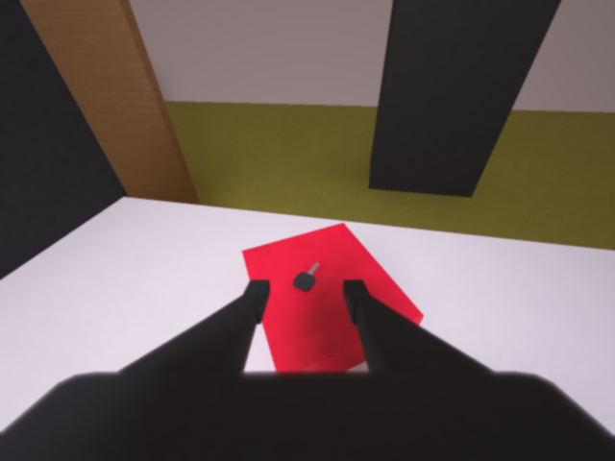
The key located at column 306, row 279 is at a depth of 30.2 cm.
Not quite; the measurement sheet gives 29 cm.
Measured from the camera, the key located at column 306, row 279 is 29 cm away.
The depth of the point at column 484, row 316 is 31 cm.
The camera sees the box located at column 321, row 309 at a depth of 26.3 cm.
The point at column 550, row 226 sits 150.8 cm from the camera.
